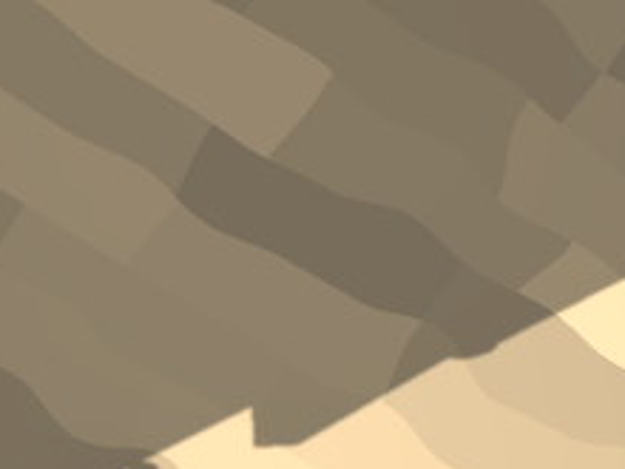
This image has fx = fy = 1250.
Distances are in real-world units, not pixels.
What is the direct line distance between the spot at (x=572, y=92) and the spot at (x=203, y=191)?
Looks like 52 mm.

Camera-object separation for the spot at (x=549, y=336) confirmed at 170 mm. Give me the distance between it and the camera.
According to the information above, 170 mm.

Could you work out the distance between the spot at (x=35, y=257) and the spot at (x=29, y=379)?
I get 16 mm.

